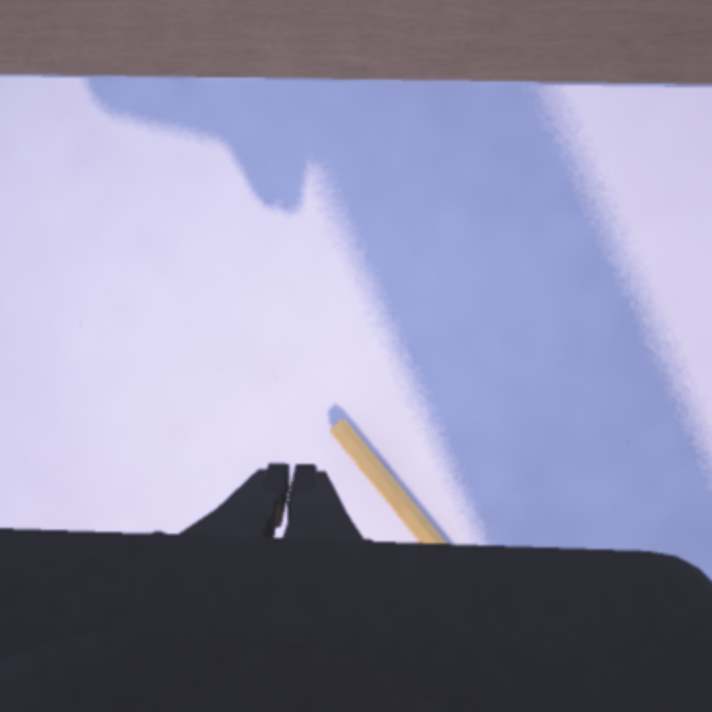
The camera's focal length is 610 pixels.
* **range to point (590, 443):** 22.8 centimeters
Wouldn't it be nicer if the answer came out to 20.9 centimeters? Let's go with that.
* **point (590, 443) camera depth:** 22.8 centimeters
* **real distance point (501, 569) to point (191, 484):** 21.8 centimeters
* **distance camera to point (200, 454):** 27.7 centimeters
